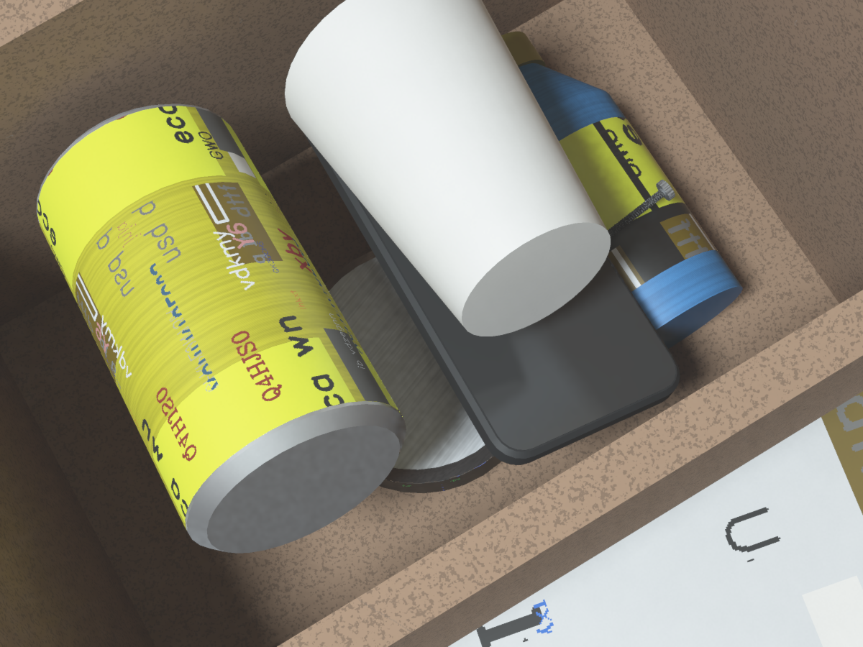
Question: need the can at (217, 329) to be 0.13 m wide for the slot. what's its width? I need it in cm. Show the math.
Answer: Distance from the camera ≈ 40.0 cm
Endpoints: (115, 382), (312, 265)
Size in pixels = √((312 − 115)² + (382 − 265)²) = 229 px
Focal length ≈ 1420 px
Real size = distance from the camera × size in pixels ÷ focal length = 40.0 × 229 ÷ 1420 = 6.5 cm
